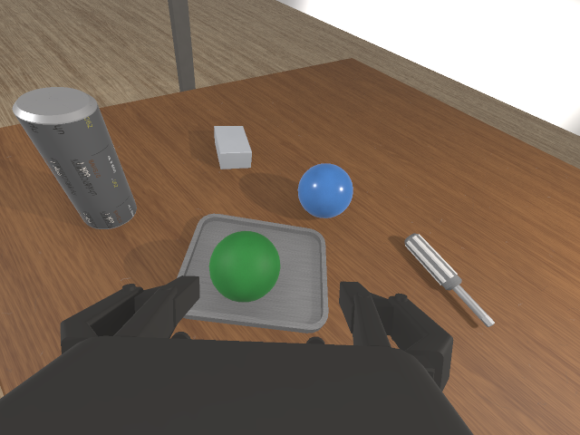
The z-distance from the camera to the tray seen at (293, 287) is 277 mm.
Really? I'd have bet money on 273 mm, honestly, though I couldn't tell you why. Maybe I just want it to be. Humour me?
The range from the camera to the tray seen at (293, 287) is 277 mm.
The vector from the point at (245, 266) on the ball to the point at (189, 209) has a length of 150 mm.
